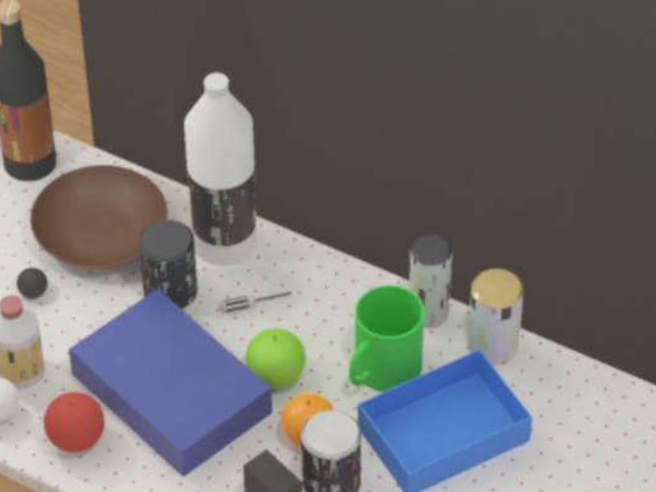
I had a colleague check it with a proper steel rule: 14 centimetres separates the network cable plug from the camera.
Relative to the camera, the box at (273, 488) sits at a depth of 309 centimetres.
